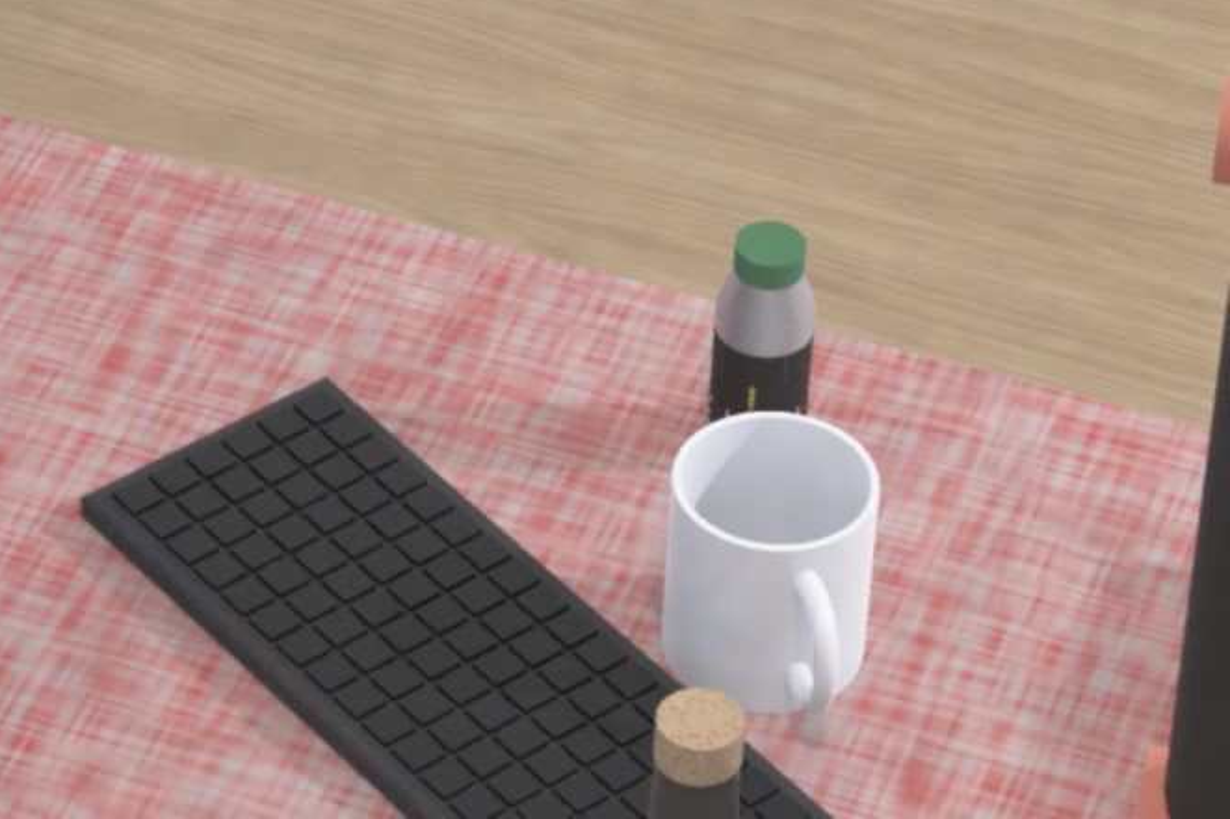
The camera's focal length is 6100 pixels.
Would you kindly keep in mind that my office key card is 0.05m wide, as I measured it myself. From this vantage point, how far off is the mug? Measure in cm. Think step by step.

Real size: about 8.2 cm
Edges: (668, 555), (870, 570)
Size in the image = sqrt((870 - 668)^2 + (570 - 555)^2) = 203 px
Distance from the camera = focal length * real size / size in the image = 6100 * 8.2 / 203 = 246.4 cm
